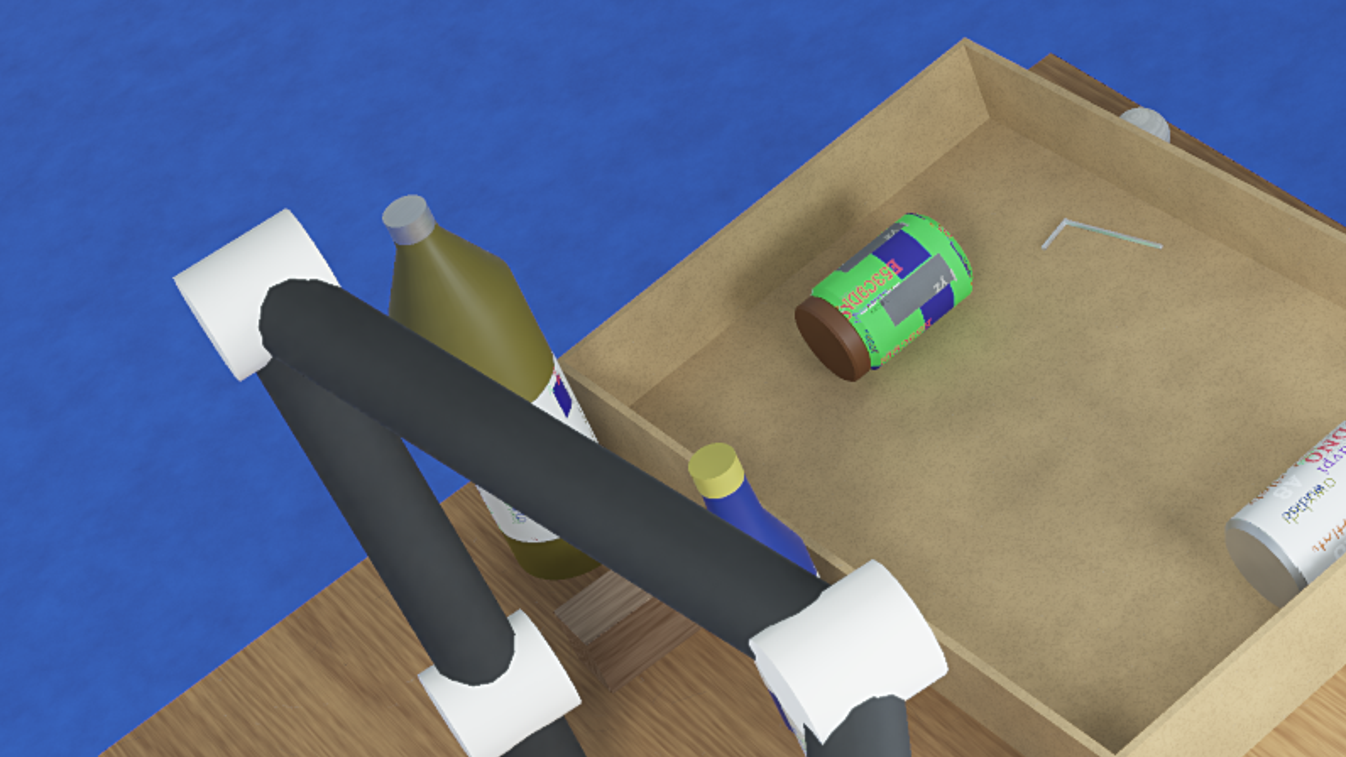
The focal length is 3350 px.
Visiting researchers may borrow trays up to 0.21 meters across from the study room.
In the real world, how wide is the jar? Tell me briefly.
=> 0.07 meters, roughly.
